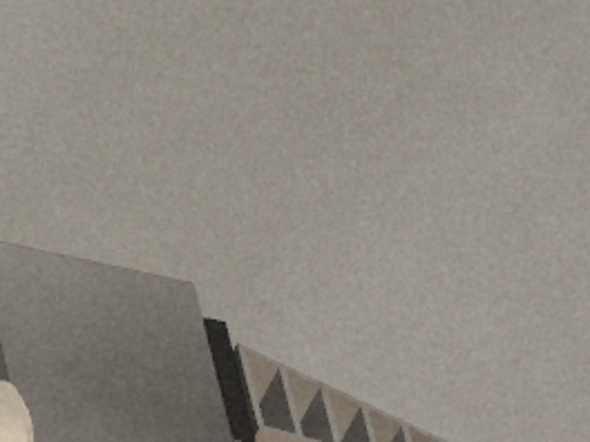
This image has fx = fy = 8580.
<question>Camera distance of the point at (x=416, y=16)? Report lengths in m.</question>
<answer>2.4 meters.</answer>
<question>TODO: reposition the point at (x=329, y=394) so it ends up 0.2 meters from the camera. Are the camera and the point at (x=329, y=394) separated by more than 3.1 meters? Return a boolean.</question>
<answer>False</answer>
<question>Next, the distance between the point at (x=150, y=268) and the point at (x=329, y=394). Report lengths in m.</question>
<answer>0.4 meters.</answer>
